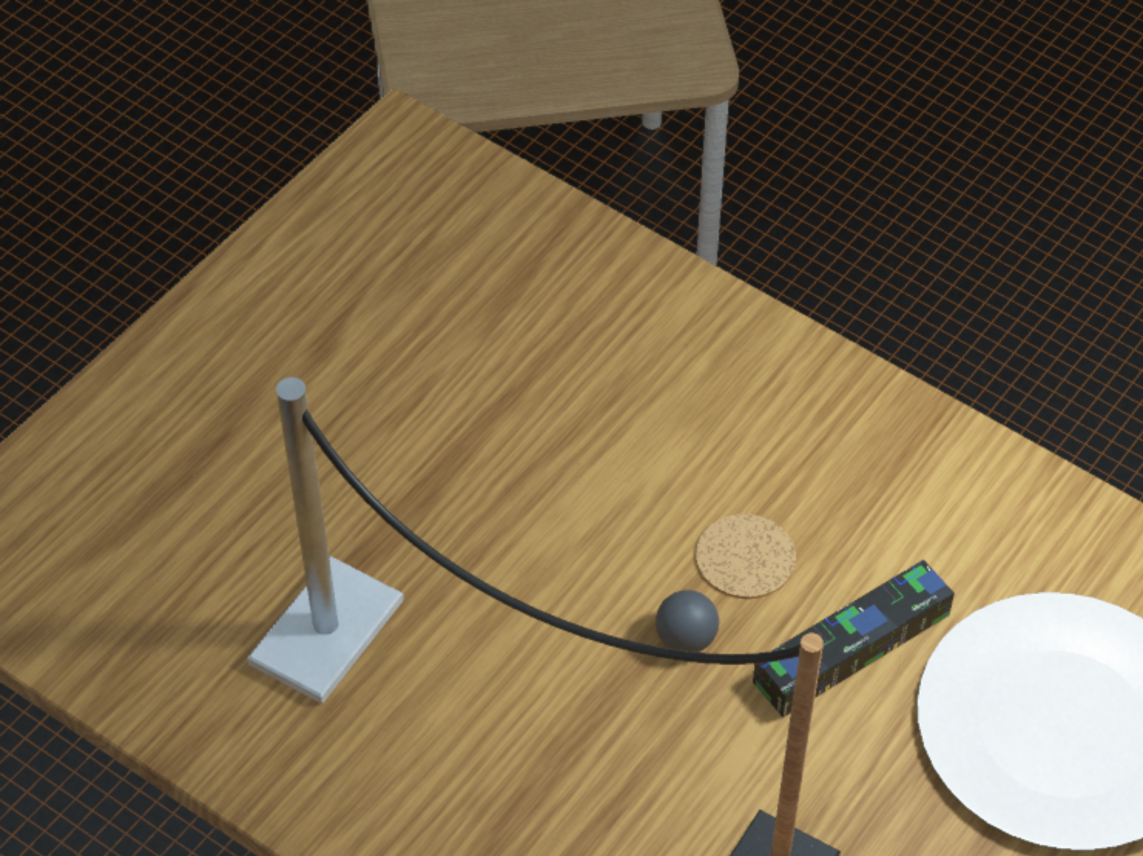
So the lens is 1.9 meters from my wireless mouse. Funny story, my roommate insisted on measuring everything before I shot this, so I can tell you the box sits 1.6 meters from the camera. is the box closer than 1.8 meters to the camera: yes
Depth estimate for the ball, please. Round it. The ball sits 1.6 meters from the camera.
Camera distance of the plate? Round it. The depth at the plate is 1.6 meters.
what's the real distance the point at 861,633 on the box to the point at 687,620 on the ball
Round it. The 3D distance between the point at 861,633 on the box and the point at 687,620 on the ball comes to 0.1 meters.
